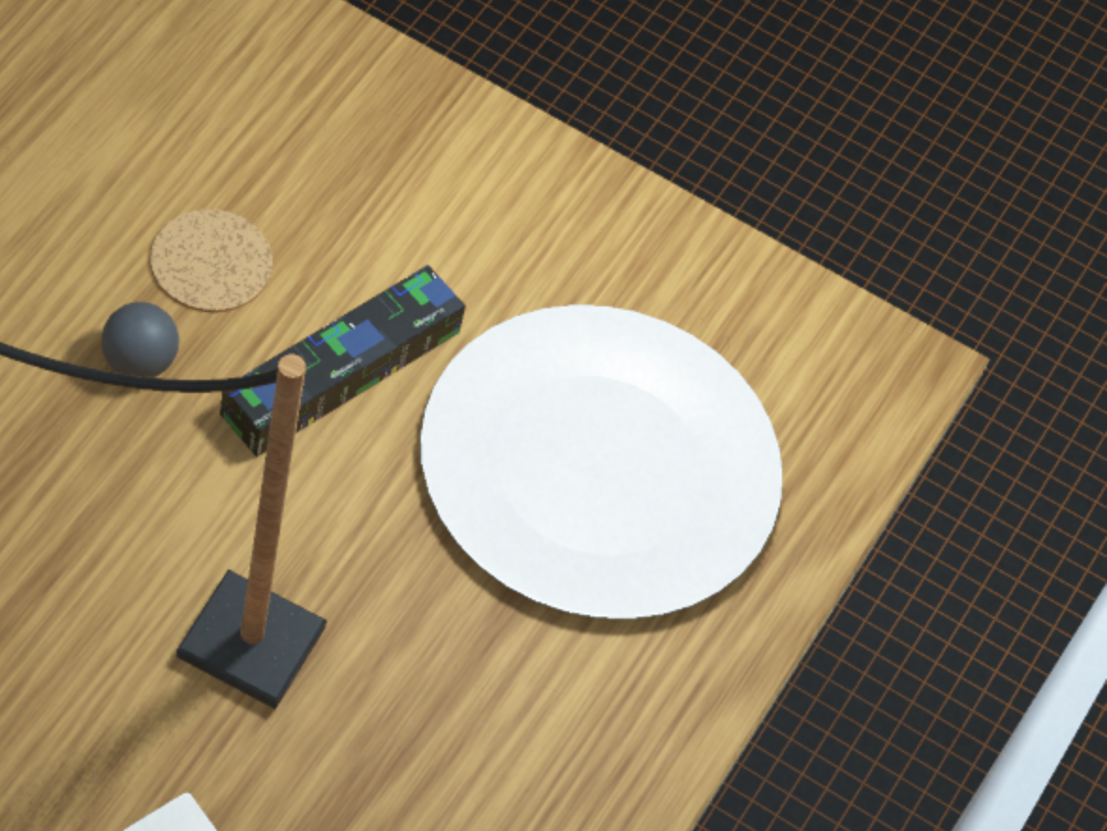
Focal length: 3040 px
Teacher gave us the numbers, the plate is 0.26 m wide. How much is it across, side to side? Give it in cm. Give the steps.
Actual size ≈ 26.0 cm (given)
There's nothing to calculate: the width is 26.0 cm.
